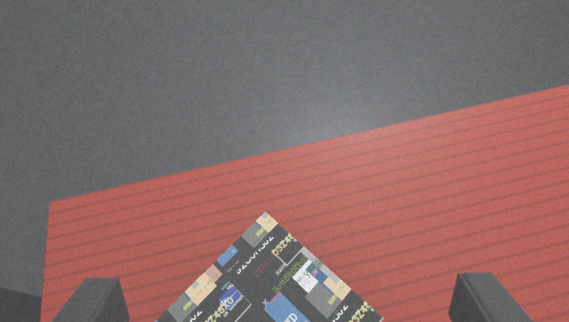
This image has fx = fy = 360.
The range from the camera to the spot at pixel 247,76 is 65 inches.
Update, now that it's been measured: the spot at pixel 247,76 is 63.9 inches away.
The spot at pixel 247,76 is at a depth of 63.9 inches.
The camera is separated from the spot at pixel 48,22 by 72.9 inches.
